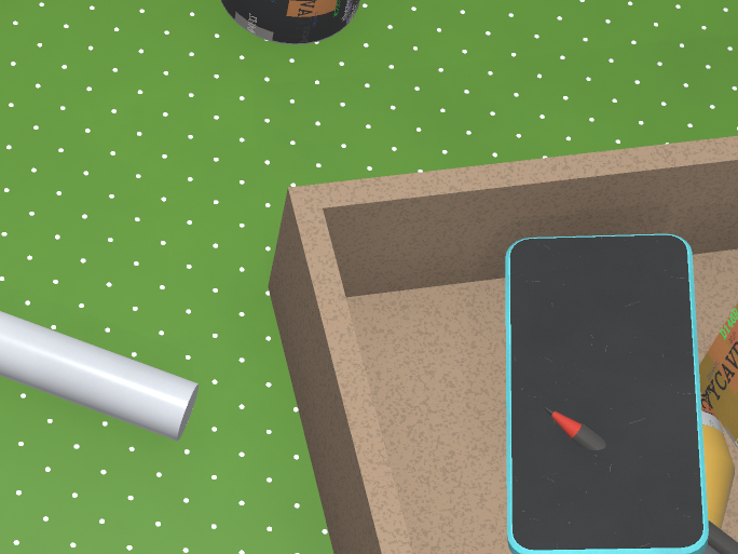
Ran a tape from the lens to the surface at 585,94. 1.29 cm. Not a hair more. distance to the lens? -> 1.29 cm can't be right. It looks like about 1.29 meters.
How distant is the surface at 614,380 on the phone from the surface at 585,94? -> about 0.21 meters
